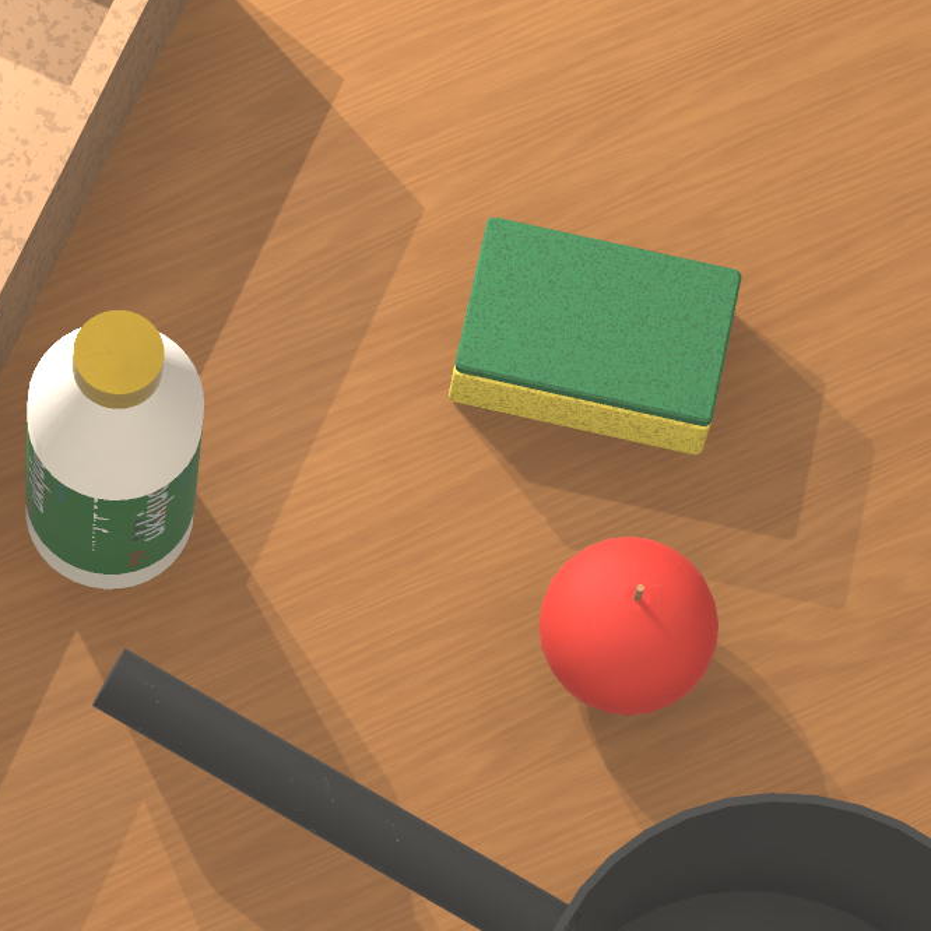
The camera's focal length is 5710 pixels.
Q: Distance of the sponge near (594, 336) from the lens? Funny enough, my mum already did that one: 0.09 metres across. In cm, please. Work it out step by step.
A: Physical size ≈ 9.0 cm, as given
Endpoints: (467, 307), (723, 364)
Size in the image = √((723 - 467)² + (364 - 307)²) = 262 px
Depth = focal length × physical size / size in the image = 5710 × 9.0 / 262 = 196.1 cm
